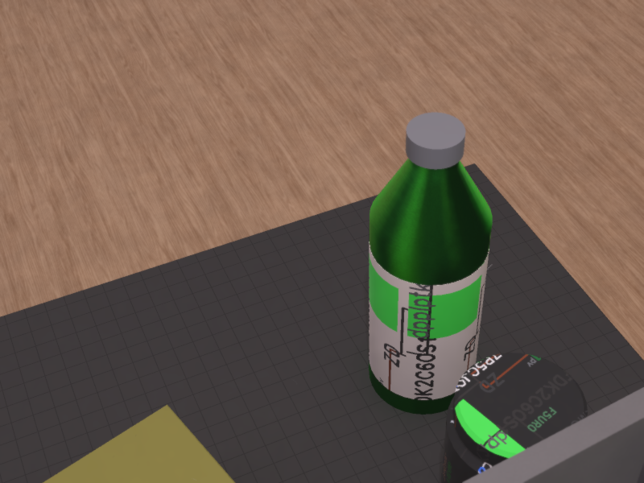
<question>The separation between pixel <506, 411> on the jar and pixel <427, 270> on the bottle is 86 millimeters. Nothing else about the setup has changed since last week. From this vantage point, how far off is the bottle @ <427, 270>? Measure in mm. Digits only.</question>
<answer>541</answer>
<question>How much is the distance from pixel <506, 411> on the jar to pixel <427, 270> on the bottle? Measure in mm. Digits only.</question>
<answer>86</answer>
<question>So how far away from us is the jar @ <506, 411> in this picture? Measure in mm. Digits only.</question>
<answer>502</answer>
